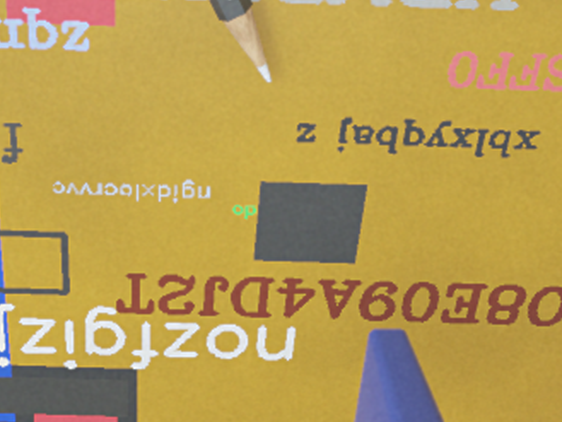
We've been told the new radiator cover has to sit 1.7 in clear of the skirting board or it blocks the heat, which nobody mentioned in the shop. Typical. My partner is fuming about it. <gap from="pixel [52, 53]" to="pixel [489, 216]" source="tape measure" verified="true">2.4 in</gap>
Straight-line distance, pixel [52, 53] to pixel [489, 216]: 2.4 in.
